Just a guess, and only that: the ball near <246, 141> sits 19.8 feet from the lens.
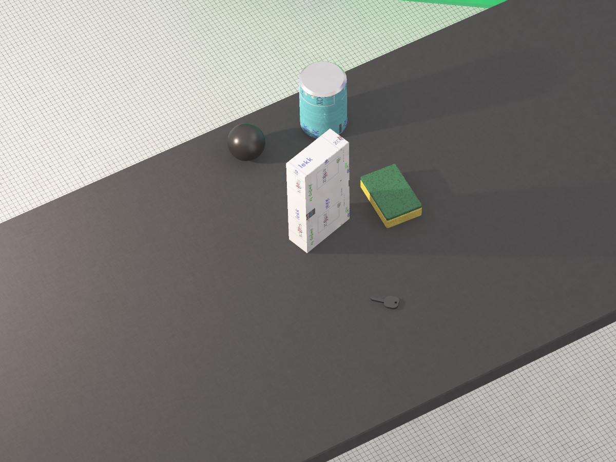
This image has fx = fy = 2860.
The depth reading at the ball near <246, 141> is 14.5 feet.
